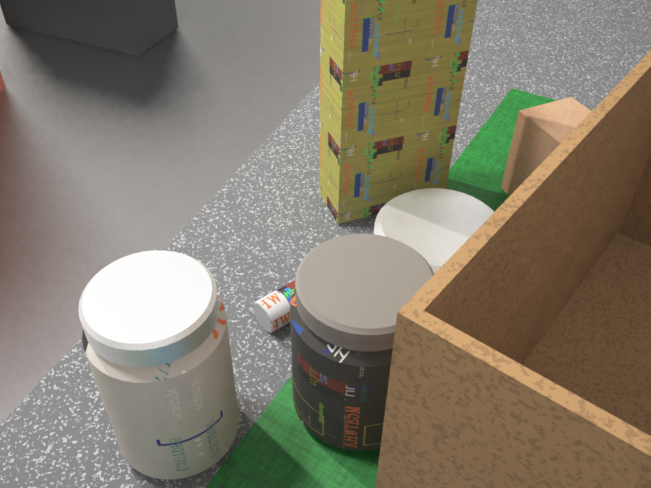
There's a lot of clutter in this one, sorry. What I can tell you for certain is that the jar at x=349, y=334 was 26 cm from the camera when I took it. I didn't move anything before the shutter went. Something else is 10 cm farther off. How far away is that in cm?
36 cm

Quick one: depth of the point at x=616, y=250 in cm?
41.7 cm

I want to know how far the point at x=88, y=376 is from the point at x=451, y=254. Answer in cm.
20.2 cm

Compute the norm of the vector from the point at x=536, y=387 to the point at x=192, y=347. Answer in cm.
13.6 cm

